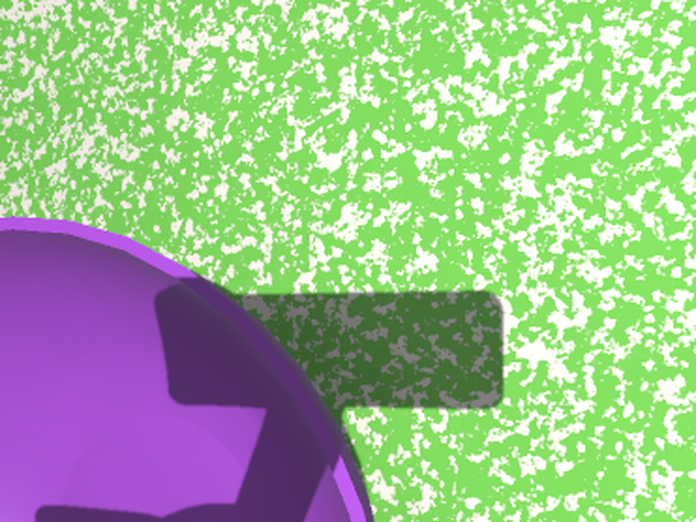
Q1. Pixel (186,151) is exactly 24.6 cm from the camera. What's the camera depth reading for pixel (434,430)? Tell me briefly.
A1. 20.9 cm from the camera.

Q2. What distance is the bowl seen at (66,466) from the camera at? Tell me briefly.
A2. Depth: 24.3 cm.

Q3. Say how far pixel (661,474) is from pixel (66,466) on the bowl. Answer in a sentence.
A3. It comes to 20.9 cm.

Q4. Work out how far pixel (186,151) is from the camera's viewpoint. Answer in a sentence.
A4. That's 24.6 cm.

